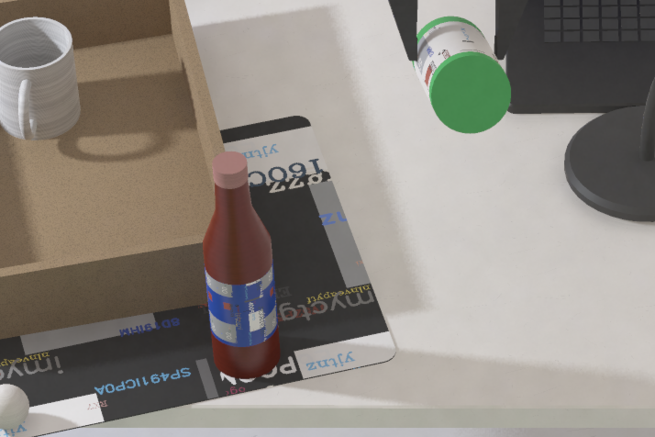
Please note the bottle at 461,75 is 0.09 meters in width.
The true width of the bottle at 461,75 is 0.09 meters.
